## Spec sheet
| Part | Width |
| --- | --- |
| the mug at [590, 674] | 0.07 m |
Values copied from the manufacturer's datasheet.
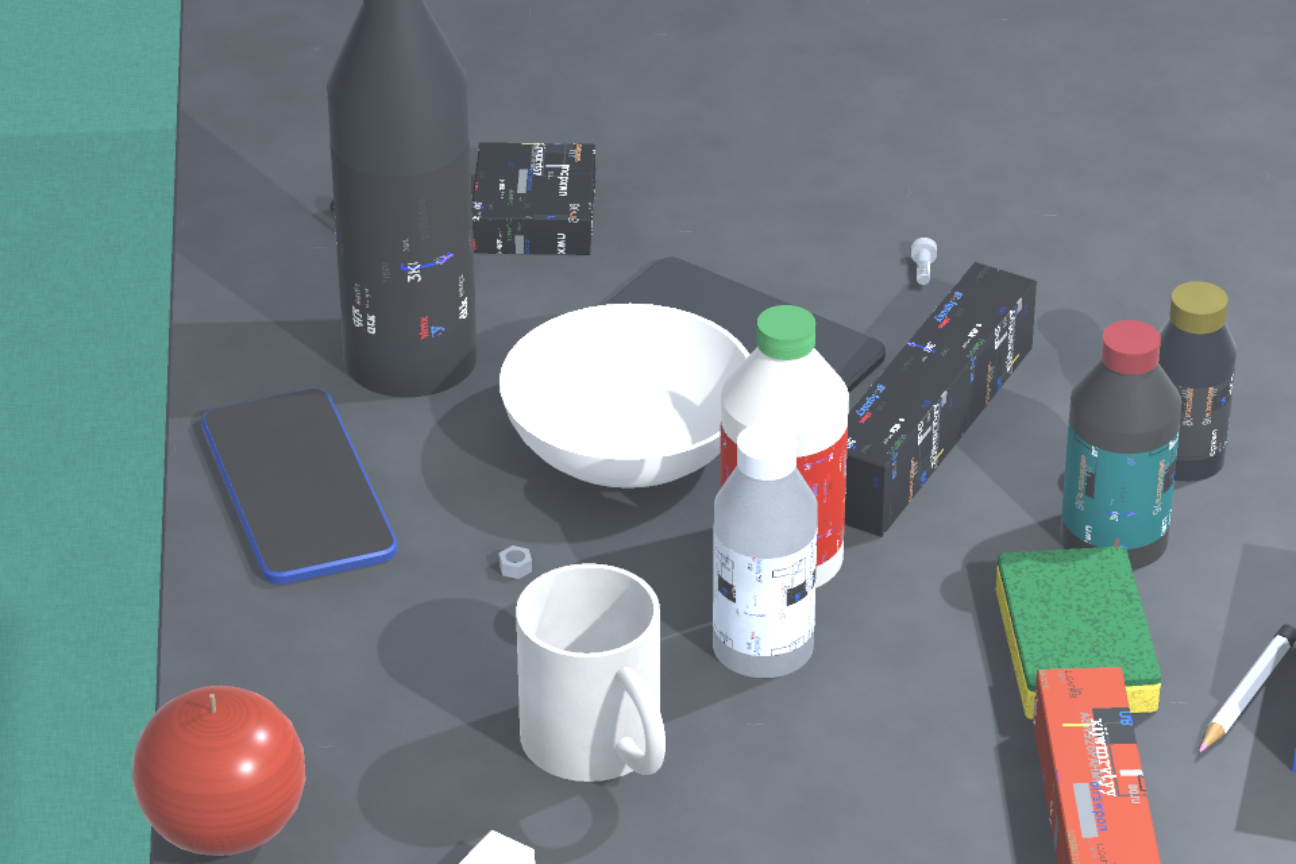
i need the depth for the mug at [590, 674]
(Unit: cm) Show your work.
Physical span ≈ 7.0 cm (from the question)
Edge pixels: (519, 675), (659, 669)
Apparent span = √((659 - 519)² + (675 - 669)²) = 140 px
Focal length ≈ 4050 px
Depth = focal length × physical span / apparent span = 4050 × 7.0 / 140 = 202.5 cm
